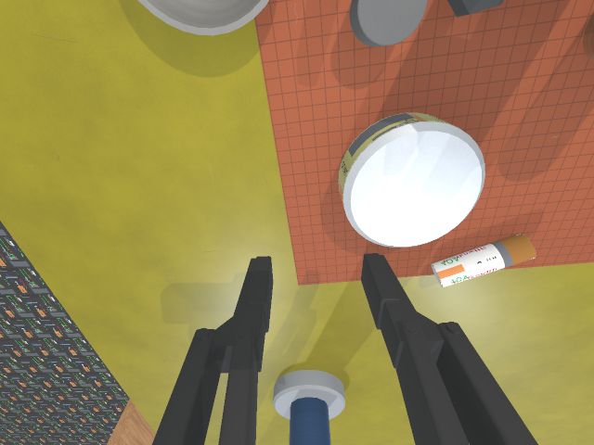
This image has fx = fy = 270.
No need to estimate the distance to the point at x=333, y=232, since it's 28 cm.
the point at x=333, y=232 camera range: 28 cm.
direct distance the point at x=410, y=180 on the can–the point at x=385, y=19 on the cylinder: 10.3 cm.
